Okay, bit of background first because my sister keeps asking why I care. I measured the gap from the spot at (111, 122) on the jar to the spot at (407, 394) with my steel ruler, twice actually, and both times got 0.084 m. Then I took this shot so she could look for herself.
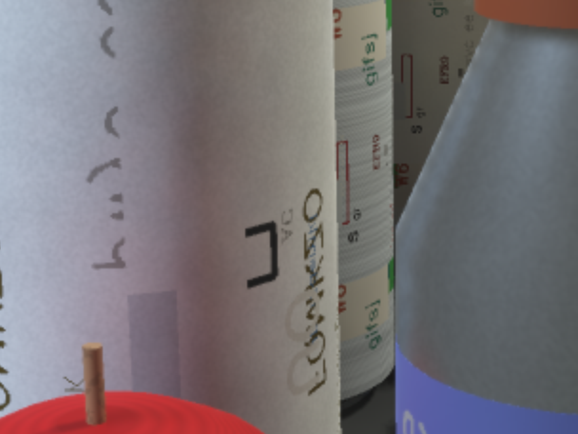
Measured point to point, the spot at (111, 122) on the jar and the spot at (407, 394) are 0.084 m apart.
